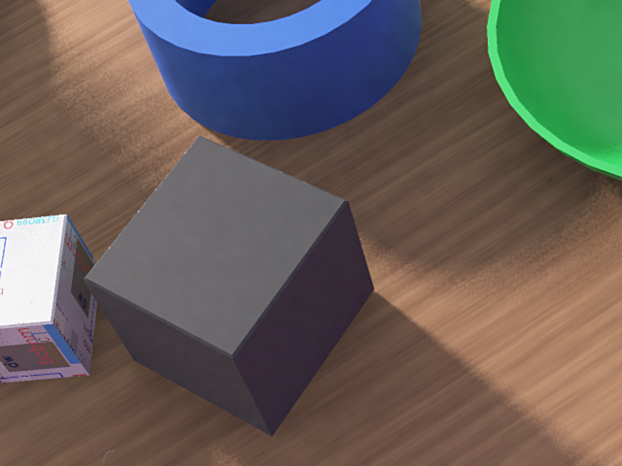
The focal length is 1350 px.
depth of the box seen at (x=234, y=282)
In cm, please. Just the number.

40.3

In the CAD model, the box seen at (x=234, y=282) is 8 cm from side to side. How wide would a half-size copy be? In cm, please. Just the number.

4

